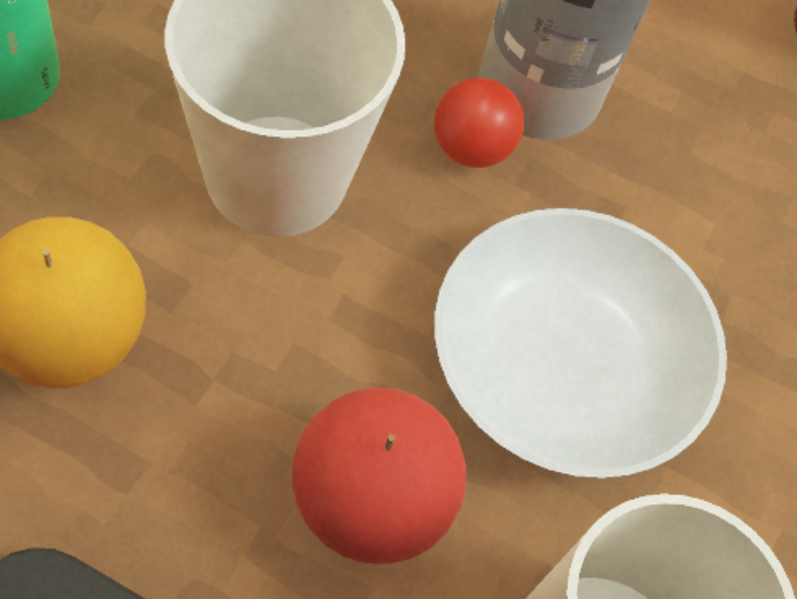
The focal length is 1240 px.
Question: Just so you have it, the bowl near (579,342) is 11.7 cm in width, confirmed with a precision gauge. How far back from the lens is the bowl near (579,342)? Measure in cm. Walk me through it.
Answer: Physical size ~ 11.7 cm (from the question)
Edges: (475, 238), (683, 446)
Size in the image = sqrt((683 - 475)**2 + (446 - 238)**2) = 294 px
Depth = focal length * physical size / size in the image = 1240 * 11.7 / 294 = 49.3 cm
